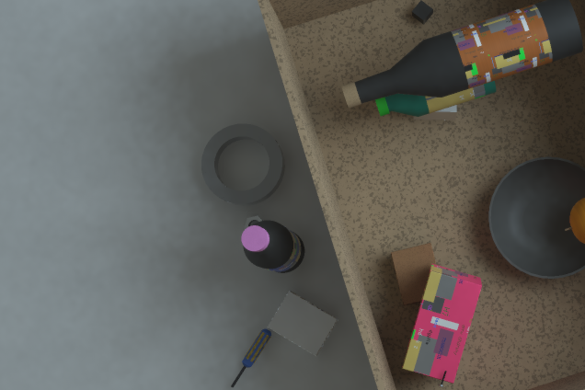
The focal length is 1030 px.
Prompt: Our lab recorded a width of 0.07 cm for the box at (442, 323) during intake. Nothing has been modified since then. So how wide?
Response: About 0.07 m, going by the photo. Is 0.07 cm a typo?

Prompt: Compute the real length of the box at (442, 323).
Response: Approximately 0.14 m

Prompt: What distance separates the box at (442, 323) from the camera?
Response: Approximately 1.3 m

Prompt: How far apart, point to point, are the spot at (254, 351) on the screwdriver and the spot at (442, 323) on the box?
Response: Approximately 0.27 m

